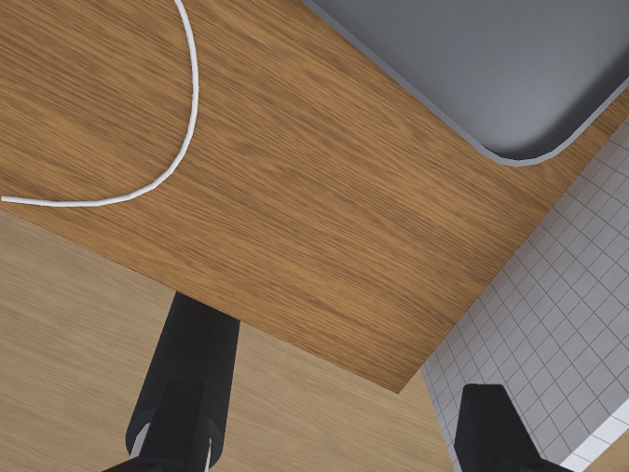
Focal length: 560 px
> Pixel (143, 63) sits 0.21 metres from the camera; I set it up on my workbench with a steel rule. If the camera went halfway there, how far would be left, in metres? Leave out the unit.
0.105
